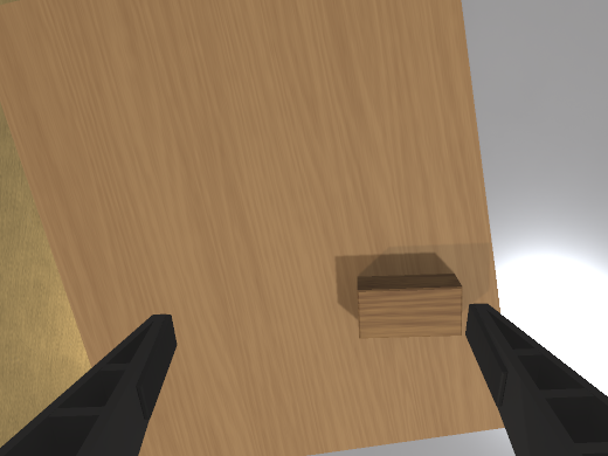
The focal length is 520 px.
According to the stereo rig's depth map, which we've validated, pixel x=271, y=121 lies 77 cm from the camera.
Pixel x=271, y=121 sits 77 cm from the camera.
